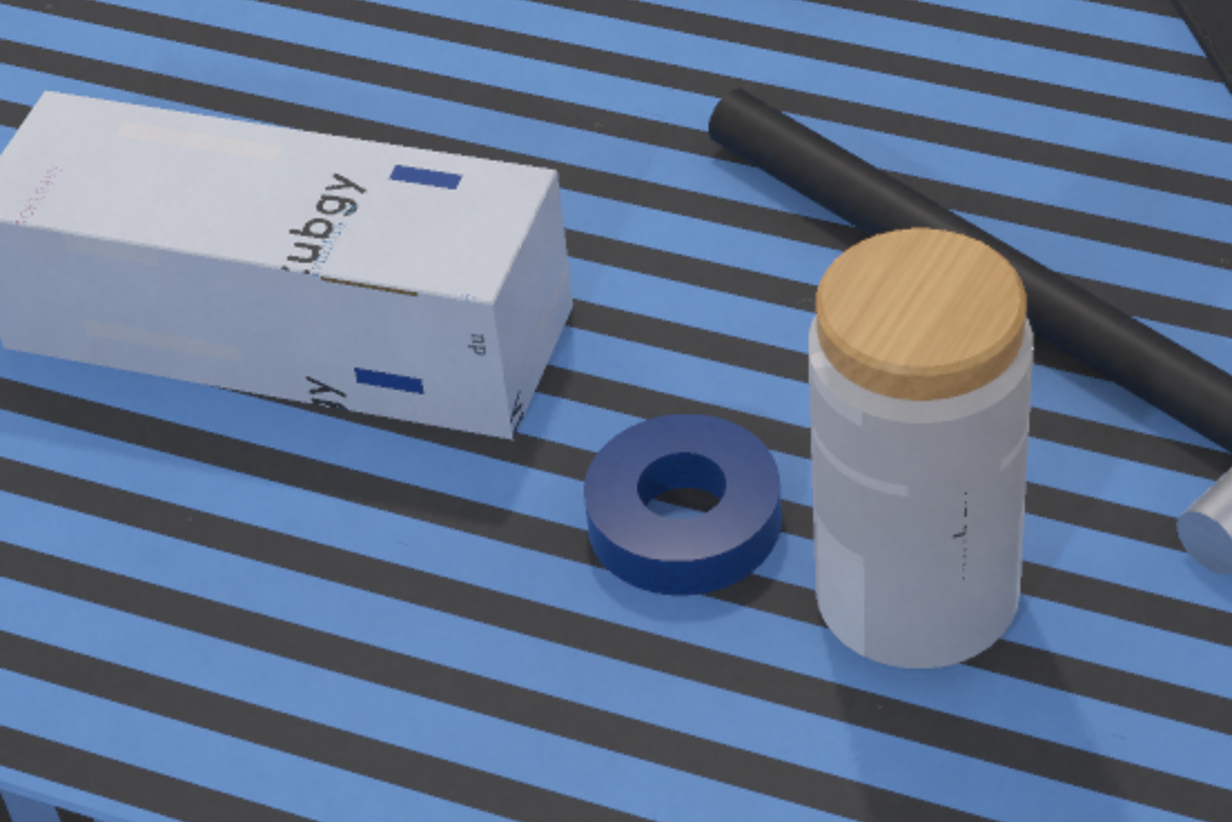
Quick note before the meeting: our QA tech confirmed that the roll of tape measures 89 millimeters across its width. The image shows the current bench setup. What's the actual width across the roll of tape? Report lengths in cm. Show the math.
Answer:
True span = 8.9 cm (from the question)
Answer: 8.9 cm
